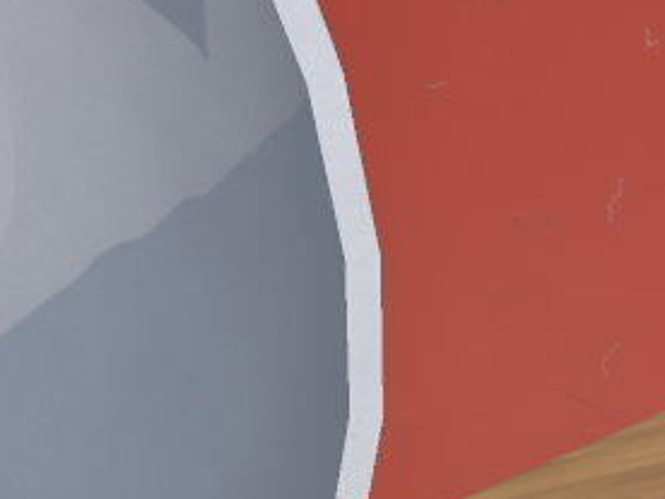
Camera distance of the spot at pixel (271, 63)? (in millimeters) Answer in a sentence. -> The depth of the spot at pixel (271, 63) is 125 millimetres.
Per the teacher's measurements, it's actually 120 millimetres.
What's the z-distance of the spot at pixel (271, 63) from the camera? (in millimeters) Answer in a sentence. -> Seen from the camera, the spot at pixel (271, 63) lies at a depth of 120 millimetres.
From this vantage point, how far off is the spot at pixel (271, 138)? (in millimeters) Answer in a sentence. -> Measured from the camera, the spot at pixel (271, 138) is 127 millimetres away.
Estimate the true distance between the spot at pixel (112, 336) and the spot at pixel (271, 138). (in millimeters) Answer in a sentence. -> A straight line from the spot at pixel (112, 336) to the spot at pixel (271, 138) would be 49 millimetres long.
